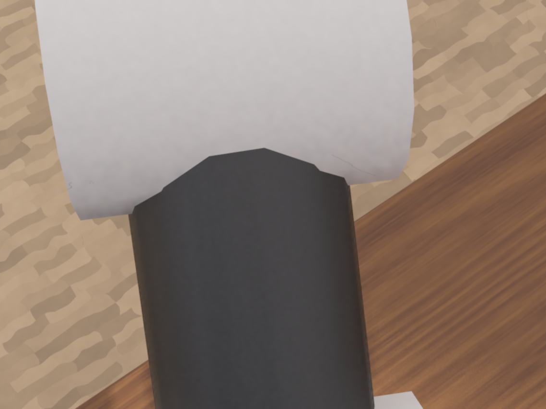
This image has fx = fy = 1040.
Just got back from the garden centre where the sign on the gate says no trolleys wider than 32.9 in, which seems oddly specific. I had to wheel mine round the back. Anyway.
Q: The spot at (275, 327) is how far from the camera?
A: ~10.3 in
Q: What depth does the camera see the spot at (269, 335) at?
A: ~10.4 in
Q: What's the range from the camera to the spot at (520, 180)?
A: ~21.9 in
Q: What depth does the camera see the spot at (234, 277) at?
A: ~10.3 in
